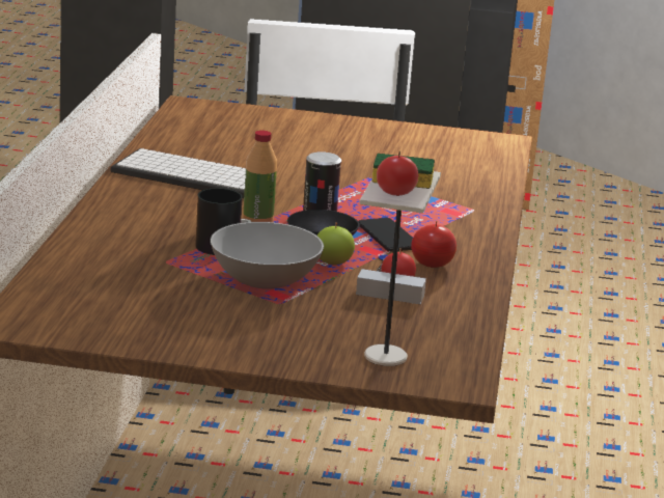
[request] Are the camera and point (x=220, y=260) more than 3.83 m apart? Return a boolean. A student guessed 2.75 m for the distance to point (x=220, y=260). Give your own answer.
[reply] false
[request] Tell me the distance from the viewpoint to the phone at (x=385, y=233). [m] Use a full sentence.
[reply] The phone at (x=385, y=233) has a depth from the camera of 3.13 m.
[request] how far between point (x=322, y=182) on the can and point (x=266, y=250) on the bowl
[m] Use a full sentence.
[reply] The 3D distance between point (x=322, y=182) on the can and point (x=266, y=250) on the bowl comes to 0.24 m.
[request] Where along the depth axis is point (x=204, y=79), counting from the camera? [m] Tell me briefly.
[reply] Point (x=204, y=79) sits 6.66 m from the camera.
